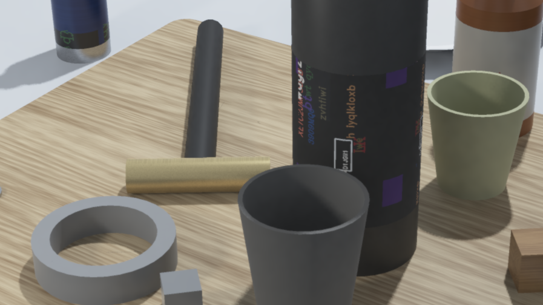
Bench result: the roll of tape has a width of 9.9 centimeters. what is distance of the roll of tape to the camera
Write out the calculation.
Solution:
Actual size = 9.9 cm (your figure)
Edges: (33, 259), (176, 242)
Size in pixels = √((176 − 33)² + (259 − 242)²) = 144 px
Focal length ≈ 1280 px
Depth = focal length × actual size ÷ size in pixels = 1280 × 9.9 ÷ 144 = 88.0 cm
